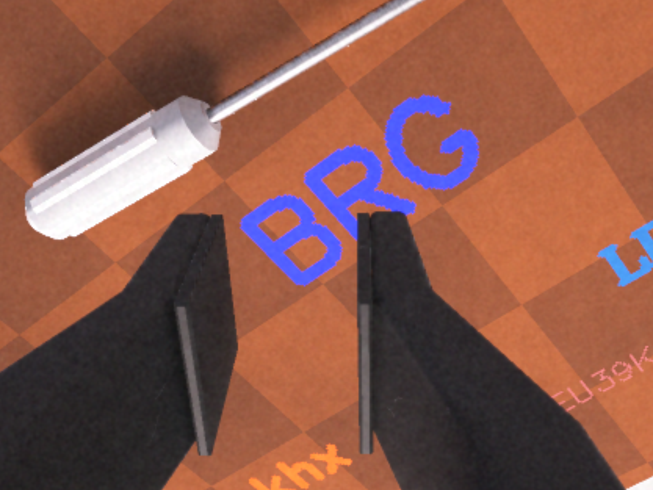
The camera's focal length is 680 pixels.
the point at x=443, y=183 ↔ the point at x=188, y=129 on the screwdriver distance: 5.7 cm.
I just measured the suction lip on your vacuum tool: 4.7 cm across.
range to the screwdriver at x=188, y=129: 13.3 cm.
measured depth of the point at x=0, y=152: 15.1 cm.
